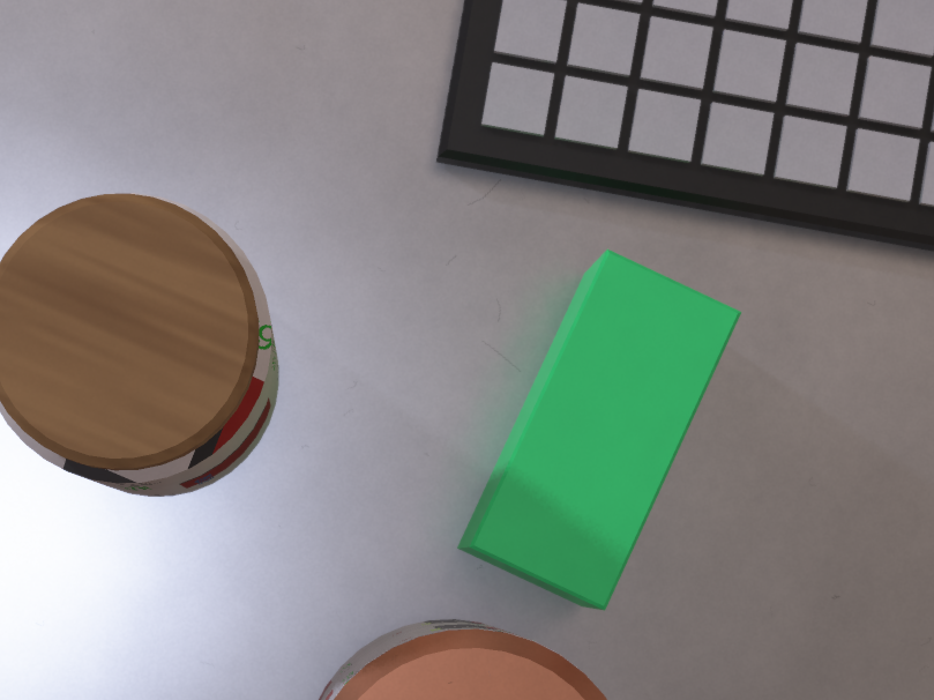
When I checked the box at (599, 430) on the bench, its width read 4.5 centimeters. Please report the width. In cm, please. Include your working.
Real size = 4.5 cm, as given
So the width is 4.5 cm.
